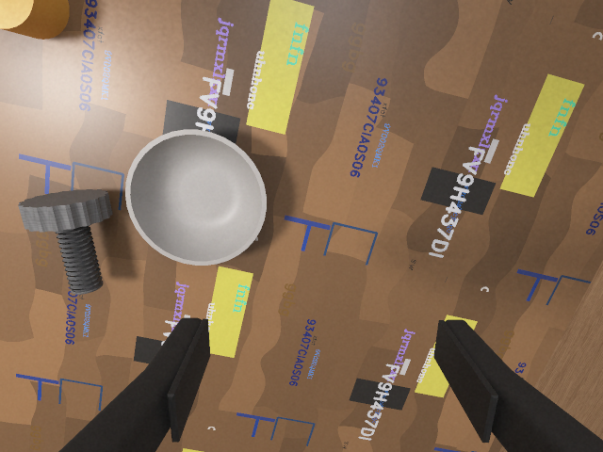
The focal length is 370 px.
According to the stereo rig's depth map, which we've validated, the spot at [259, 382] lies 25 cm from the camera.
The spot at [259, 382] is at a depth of 25 cm.
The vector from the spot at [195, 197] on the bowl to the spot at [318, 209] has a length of 7 cm.
